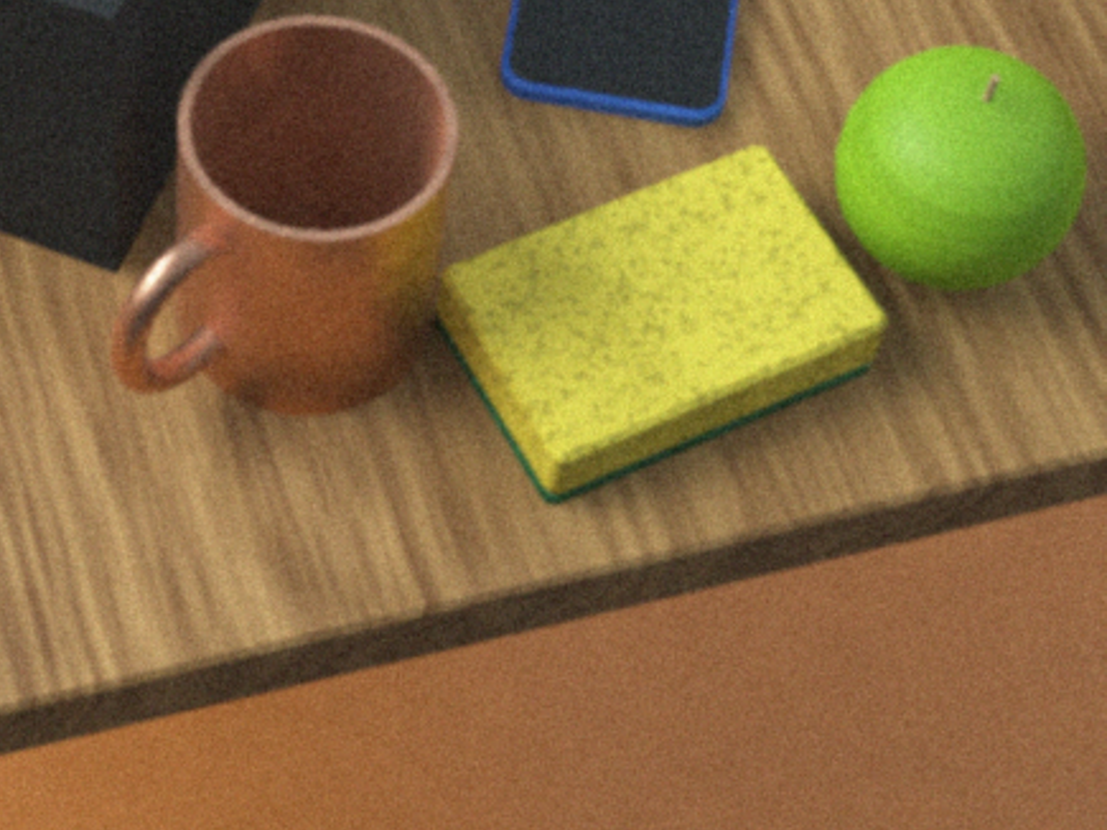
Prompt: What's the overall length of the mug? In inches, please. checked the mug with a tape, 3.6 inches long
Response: 3.6 inches

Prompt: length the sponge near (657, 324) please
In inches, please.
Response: 3.6 inches

